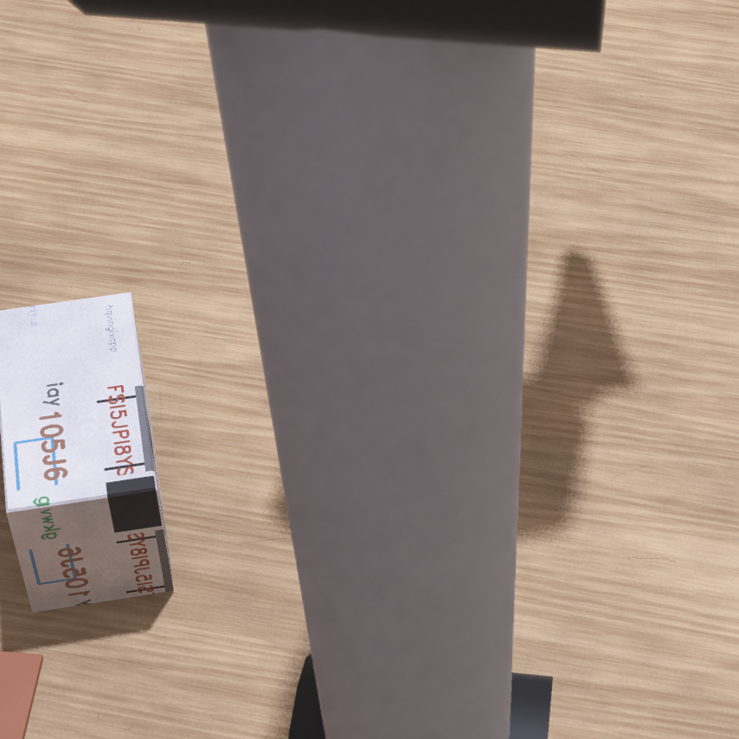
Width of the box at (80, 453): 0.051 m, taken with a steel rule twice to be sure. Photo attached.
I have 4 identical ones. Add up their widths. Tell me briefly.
That comes to 0.204 m.
